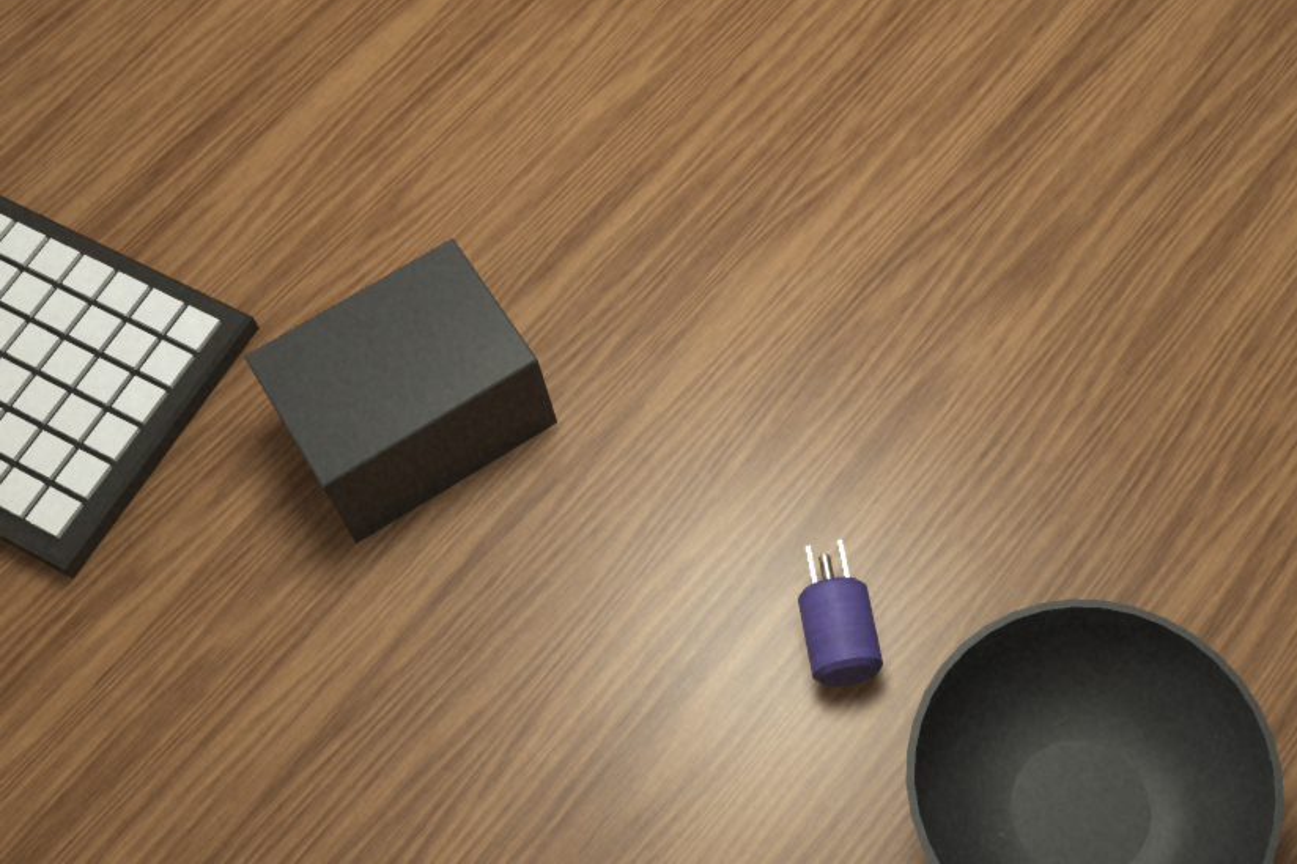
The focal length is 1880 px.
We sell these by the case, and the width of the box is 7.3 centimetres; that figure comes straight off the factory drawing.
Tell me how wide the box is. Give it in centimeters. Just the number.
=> 7.3
